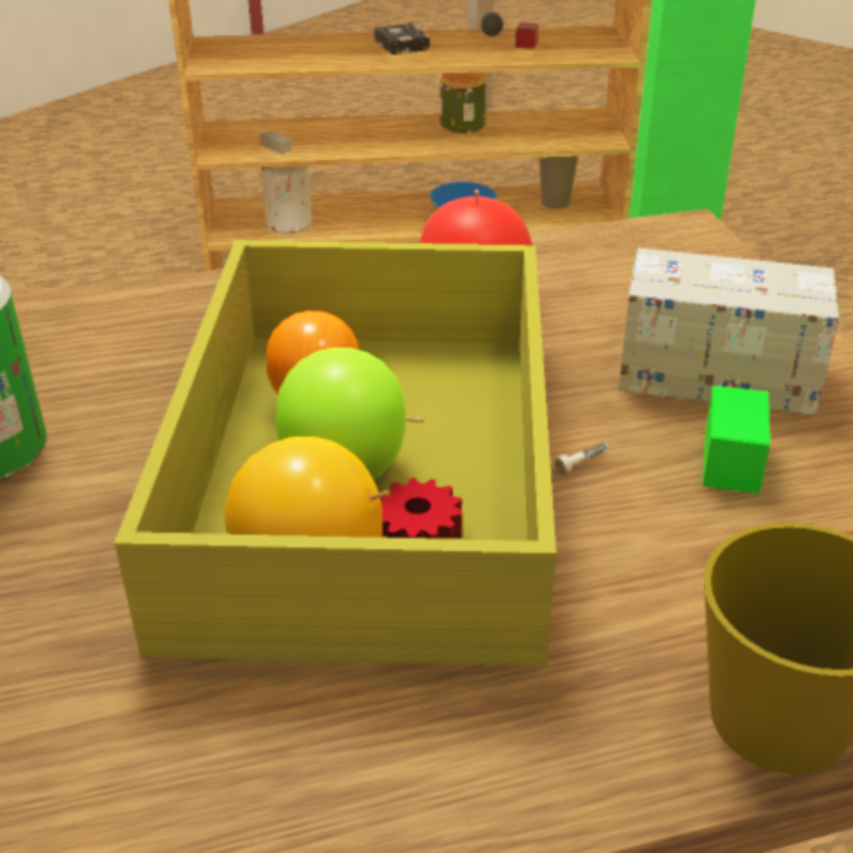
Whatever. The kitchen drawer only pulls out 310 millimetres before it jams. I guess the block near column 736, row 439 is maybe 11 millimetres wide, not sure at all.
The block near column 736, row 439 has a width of 35 millimetres.
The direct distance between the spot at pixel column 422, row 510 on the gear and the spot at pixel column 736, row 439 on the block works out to 183 millimetres.
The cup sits 539 millimetres from the camera.
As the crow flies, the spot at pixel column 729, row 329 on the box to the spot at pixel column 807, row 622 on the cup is 227 millimetres.
